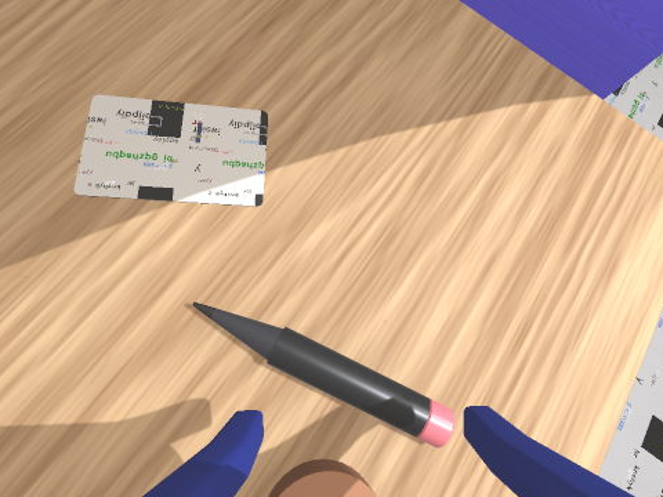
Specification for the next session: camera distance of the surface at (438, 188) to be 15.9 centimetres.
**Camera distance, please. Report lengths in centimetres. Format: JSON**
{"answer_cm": 21.1}

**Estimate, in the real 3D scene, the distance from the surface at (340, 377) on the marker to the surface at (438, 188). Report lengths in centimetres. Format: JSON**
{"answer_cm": 11.3}

